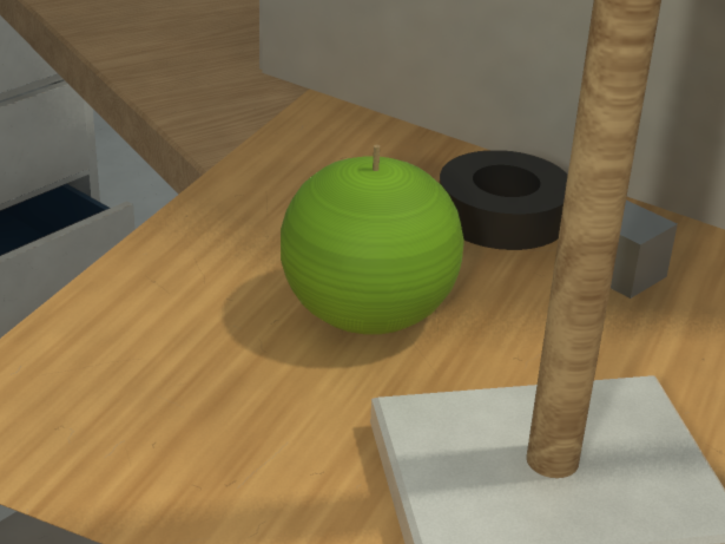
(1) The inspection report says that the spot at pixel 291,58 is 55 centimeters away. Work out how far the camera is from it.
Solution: 55 centimeters.
